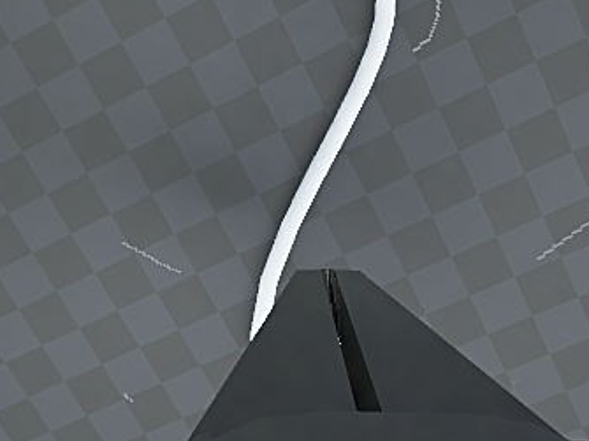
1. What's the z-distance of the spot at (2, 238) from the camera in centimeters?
17.1
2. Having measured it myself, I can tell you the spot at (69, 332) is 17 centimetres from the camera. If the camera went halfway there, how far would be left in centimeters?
8.5
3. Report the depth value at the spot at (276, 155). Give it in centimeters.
15.5
